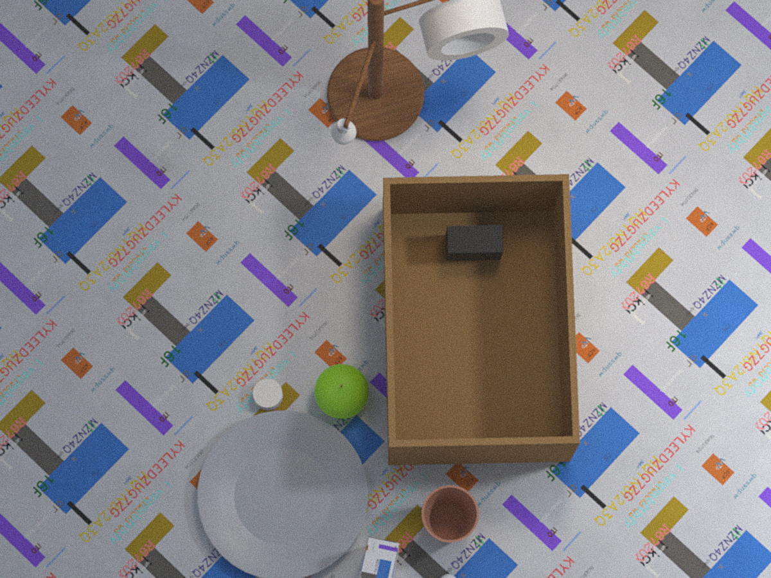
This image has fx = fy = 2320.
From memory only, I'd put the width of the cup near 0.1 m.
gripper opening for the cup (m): 0.08
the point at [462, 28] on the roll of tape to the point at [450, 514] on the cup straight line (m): 0.7
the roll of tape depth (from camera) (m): 3.12
